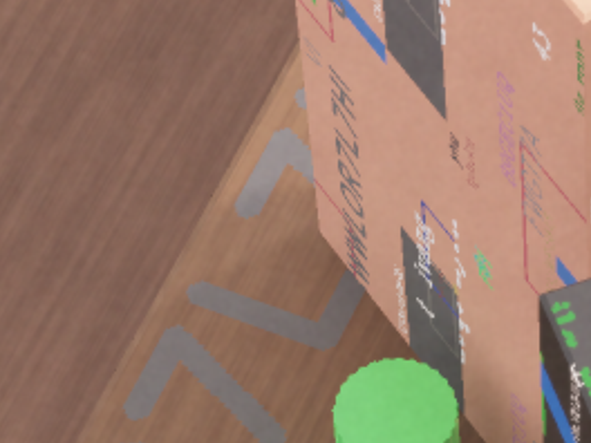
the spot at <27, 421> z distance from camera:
169.8 cm
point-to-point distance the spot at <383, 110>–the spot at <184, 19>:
99.1 cm
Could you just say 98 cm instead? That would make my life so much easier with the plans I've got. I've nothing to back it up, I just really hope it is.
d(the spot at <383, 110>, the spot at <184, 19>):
99.1 cm
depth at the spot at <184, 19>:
179.1 cm
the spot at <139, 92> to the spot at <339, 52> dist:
96.6 cm
